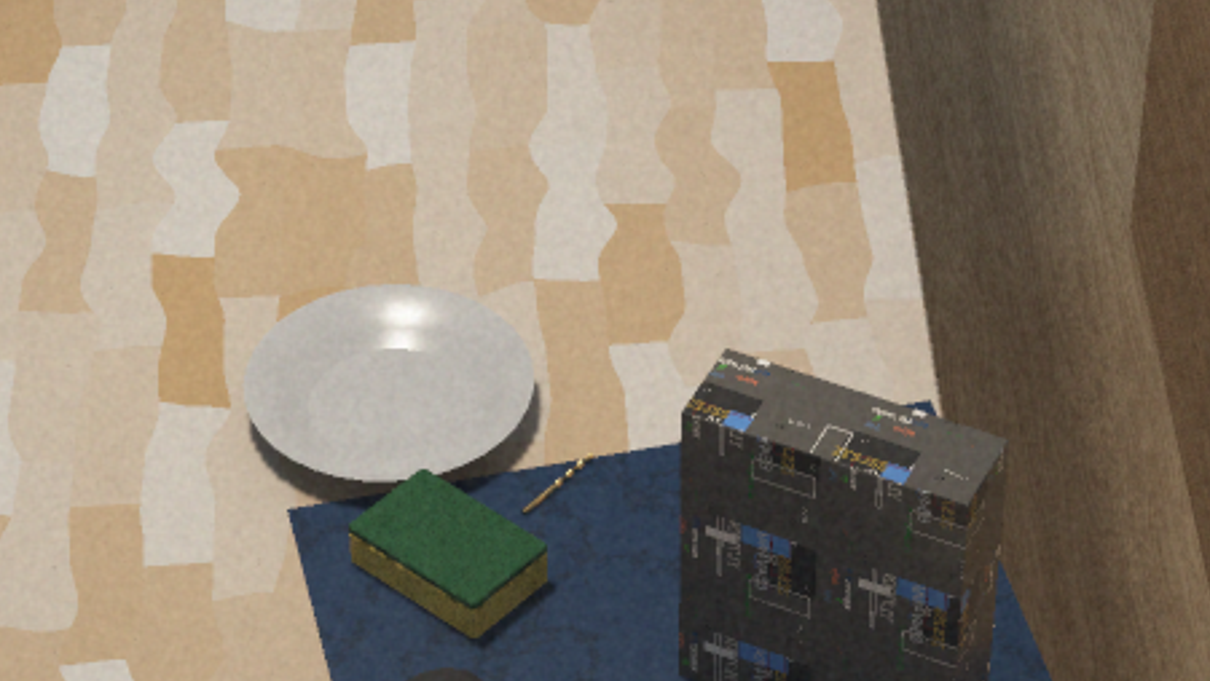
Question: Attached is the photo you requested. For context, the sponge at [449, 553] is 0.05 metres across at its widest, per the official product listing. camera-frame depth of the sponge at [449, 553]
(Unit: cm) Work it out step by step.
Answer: True span ≈ 5.0 cm (given)
Edge pixels: (415, 602), (479, 503)
Span in pixels = sqrt((479 - 415)^2 + (602 - 503)^2) = 118 px
Focal length ≈ 3990 px
Depth = focal length * true span / span in pixels = 3990 * 5.0 / 118 = 169.1 cm
